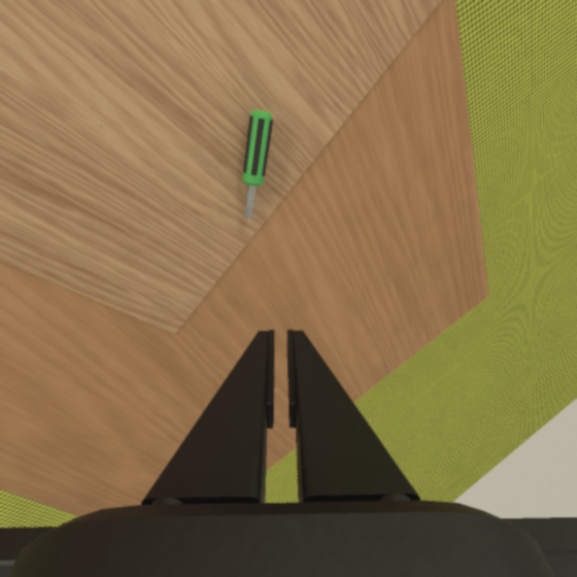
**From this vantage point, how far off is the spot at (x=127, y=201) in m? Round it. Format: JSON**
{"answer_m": 0.32}

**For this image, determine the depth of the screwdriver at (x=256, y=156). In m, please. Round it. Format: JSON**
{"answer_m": 0.33}

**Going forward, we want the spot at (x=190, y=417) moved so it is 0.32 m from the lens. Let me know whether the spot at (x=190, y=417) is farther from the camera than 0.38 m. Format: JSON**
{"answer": true}

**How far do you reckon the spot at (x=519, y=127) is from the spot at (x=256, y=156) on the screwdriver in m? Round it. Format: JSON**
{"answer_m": 1.84}

